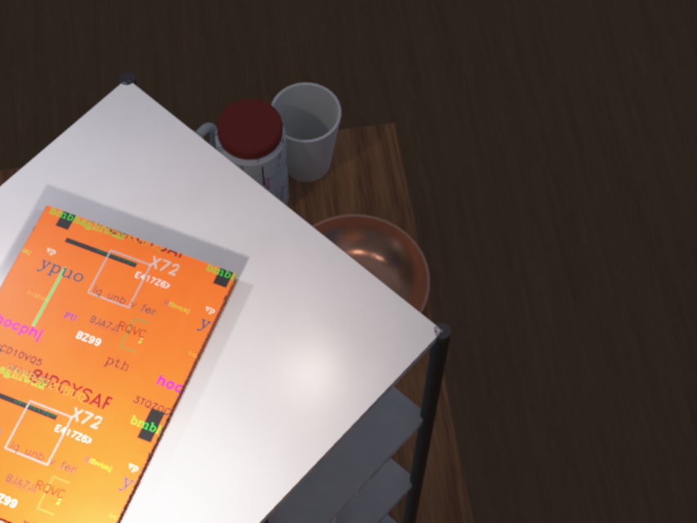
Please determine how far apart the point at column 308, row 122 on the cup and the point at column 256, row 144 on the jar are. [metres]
0.158 m
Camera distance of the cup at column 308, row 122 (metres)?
1.558 m
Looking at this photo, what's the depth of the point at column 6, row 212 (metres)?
0.996 m
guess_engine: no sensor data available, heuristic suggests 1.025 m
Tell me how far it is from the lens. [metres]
0.996 m
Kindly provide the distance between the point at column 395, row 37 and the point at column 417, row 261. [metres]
1.364 m
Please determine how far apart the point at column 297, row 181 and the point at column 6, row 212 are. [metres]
0.604 m
